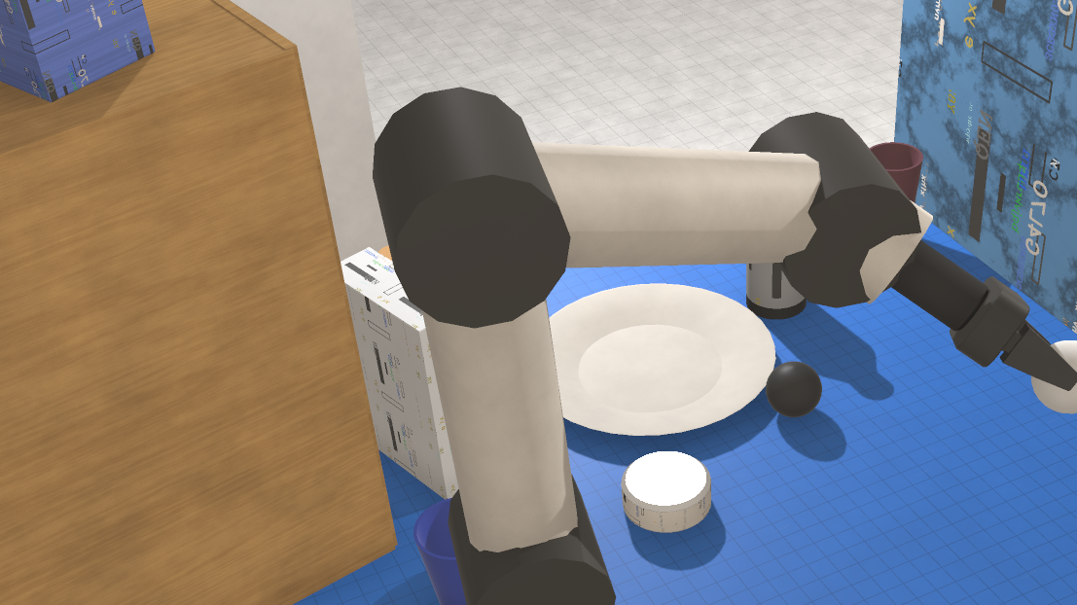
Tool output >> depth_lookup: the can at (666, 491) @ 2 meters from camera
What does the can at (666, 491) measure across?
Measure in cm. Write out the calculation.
Depth ≈ 200.0 cm (from the question)
Endpoints: (622, 492), (710, 492)
Size in the image = 710 − 622 = 88 px
Focal length ≈ 1510 px
Physical size = depth × size in the image ÷ focal length = 200.0 × 88 ÷ 1510 = 11.7 cm
